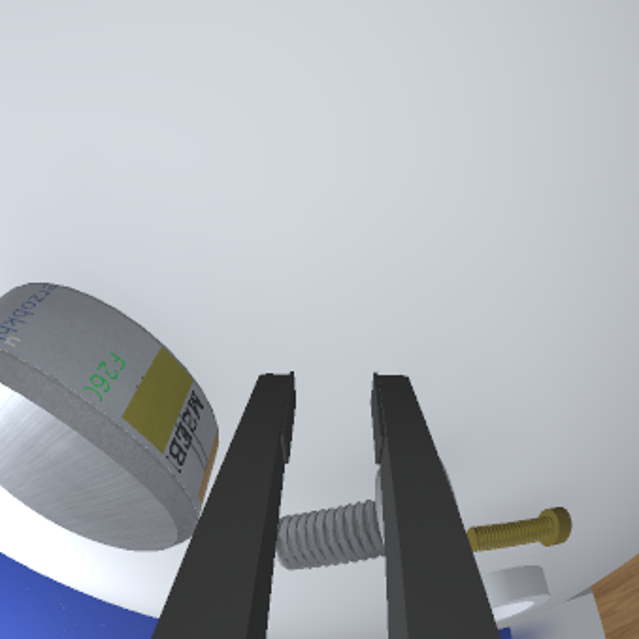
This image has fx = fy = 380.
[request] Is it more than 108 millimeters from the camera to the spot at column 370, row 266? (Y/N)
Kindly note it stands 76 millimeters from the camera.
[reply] N
